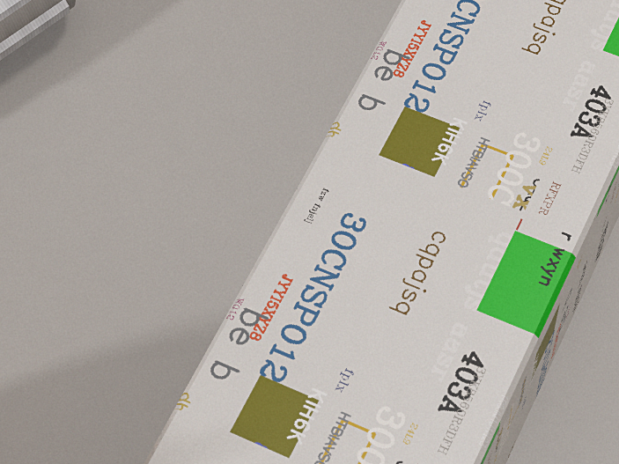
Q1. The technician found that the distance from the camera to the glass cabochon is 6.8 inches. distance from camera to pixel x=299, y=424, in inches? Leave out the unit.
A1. 10.2

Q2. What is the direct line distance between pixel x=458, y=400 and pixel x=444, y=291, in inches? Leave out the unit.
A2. 0.7

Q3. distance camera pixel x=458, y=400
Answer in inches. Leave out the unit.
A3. 10.2

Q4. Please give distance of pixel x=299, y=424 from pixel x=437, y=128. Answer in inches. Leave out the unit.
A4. 2.2

